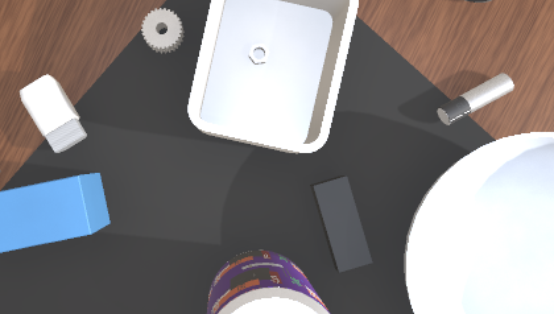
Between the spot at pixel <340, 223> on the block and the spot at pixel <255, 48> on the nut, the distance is 5.3 inches.
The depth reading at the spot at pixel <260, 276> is 11 inches.
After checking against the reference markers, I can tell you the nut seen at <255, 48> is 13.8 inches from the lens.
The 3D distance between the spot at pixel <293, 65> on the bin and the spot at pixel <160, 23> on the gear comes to 3.8 inches.
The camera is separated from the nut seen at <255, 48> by 13.8 inches.
